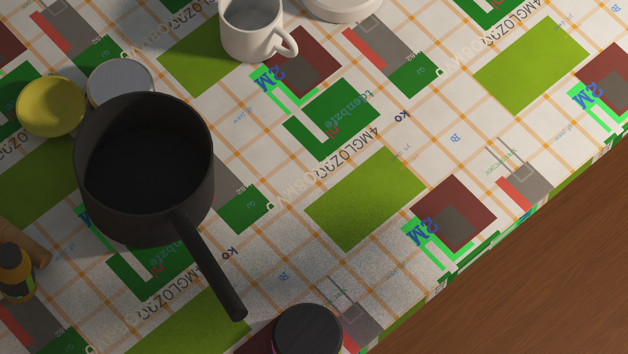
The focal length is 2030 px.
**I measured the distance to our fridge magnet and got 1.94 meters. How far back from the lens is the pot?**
2.53 meters.

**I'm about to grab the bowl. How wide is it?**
0.09 meters.

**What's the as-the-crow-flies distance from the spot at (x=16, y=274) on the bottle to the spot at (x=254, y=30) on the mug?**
0.47 meters.

